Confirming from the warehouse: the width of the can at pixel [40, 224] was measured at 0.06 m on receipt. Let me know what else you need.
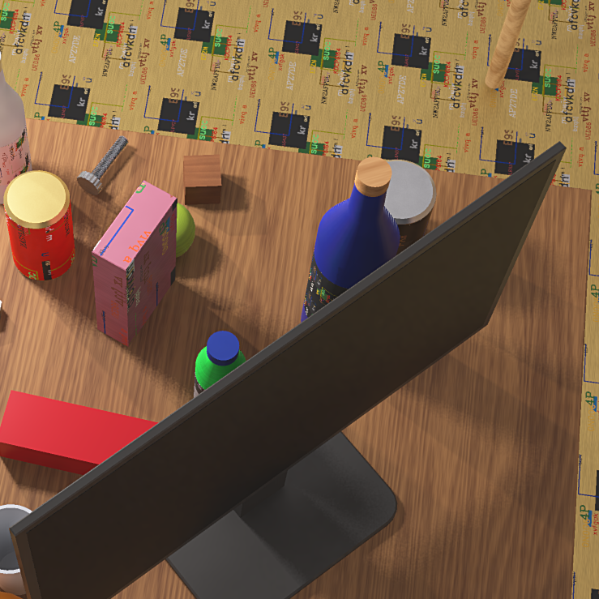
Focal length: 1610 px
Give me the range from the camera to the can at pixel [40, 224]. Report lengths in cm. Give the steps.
Actual size ≈ 6.0 cm (your figure)
Opposite edges: (8, 230), (71, 220)
Size in the image = sqrt((71 - 8)^2 + (230 - 220)^2) = 64 px
Depth = focal length * actual size / size in the image = 1610 * 6.0 / 64 = 150.9 cm
